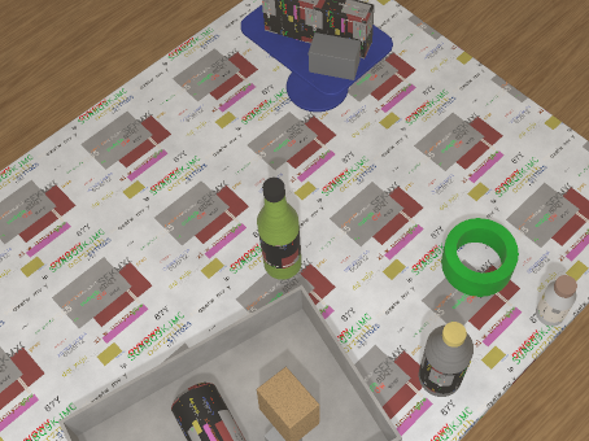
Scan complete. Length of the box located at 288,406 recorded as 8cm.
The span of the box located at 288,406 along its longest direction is 8cm.
